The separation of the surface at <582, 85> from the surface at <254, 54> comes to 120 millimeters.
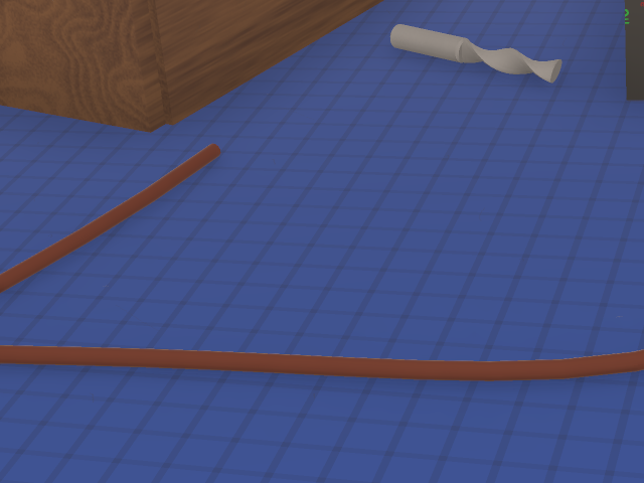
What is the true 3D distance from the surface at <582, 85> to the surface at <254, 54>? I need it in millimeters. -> 120 millimeters
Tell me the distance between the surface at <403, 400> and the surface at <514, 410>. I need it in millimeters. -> I get 27 millimeters.
